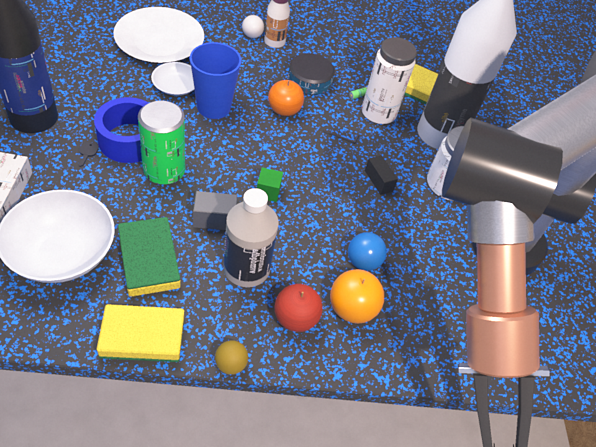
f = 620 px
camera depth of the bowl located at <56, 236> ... 896 mm.
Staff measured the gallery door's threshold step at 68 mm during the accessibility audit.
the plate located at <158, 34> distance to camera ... 1196 mm.
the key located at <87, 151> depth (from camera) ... 998 mm.
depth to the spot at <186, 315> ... 853 mm.
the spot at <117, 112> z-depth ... 1021 mm.
